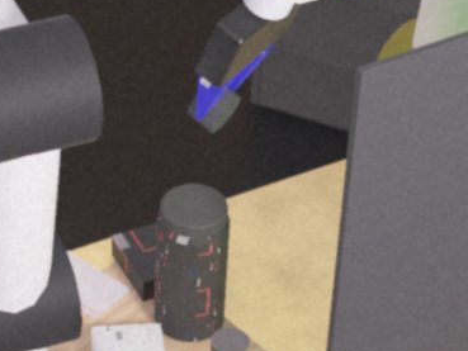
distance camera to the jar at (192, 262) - 2.03 m
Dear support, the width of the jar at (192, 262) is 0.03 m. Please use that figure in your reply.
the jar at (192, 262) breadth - 0.03 m
